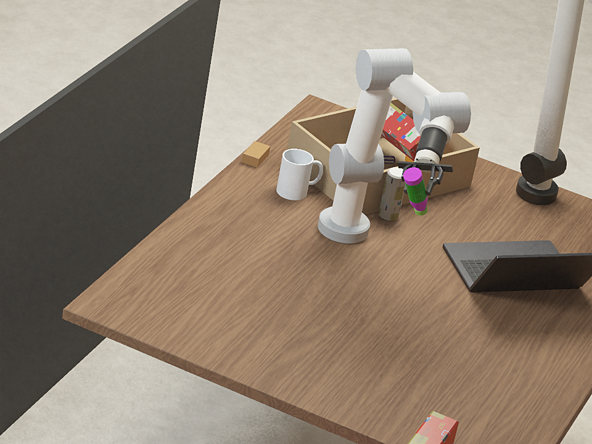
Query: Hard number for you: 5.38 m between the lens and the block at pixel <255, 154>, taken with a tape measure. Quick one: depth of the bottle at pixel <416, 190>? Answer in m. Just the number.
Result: 4.72
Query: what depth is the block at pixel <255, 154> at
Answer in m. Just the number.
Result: 5.38
